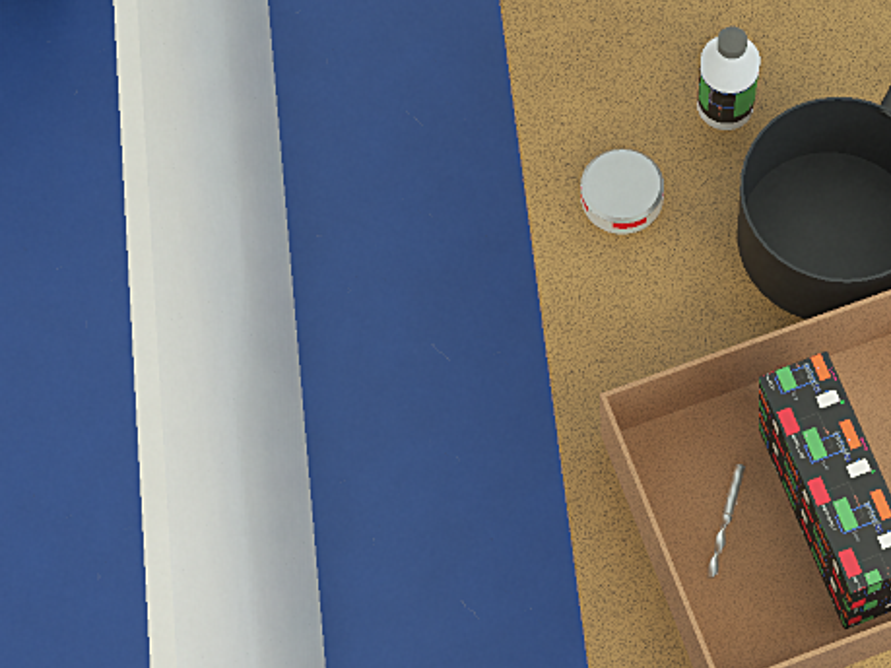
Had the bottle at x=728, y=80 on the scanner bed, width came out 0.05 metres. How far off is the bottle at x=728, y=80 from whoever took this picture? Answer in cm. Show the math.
Actual size = 5.0 cm (your figure)
Edges: (699, 76), (755, 80)
Apparent size = sqrt((755 - 699)^2 + (80 - 76)^2) = 56 px
Focal length: about 2040 px
Depth = focal length * actual size / apparent size = 2040 * 5.0 / 56 = 182.1 cm
